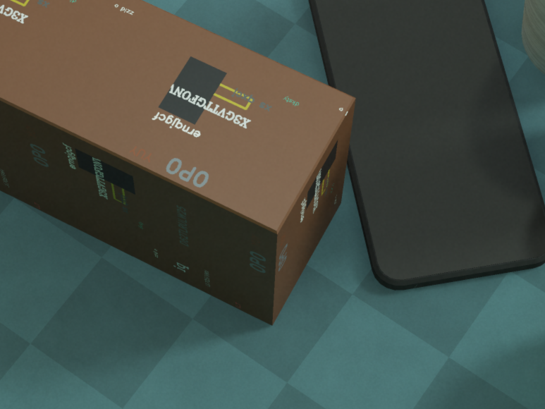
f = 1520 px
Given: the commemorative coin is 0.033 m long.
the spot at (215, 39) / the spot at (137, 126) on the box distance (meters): 0.047
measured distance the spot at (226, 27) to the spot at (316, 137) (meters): 0.144
